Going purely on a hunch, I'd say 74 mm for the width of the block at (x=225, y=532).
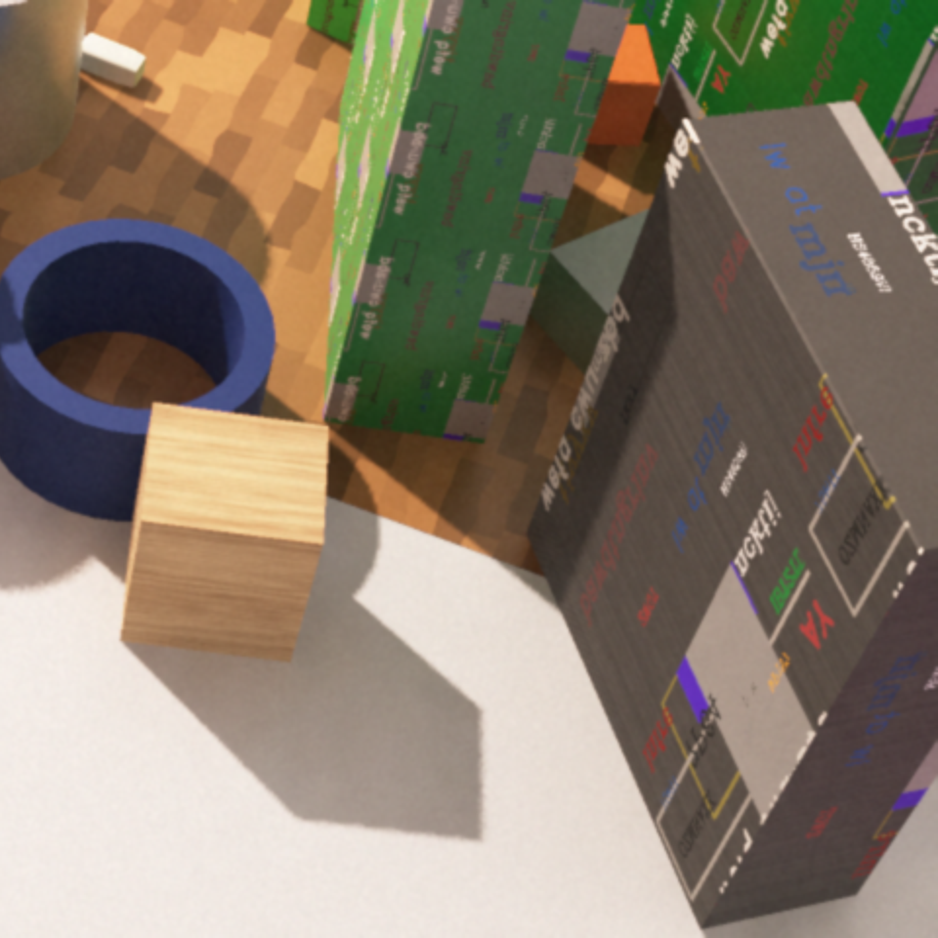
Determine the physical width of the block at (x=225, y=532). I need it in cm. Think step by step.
Depth ≈ 78.3 cm
Edges: (134, 521), (322, 545)
Size in the image = √((322 - 134)² + (545 - 521)²) = 190 px
Focal length ≈ 2520 px
Physical size = depth · size in the image / focal length = 78.3 · 190 / 2520 = 5.9 cm
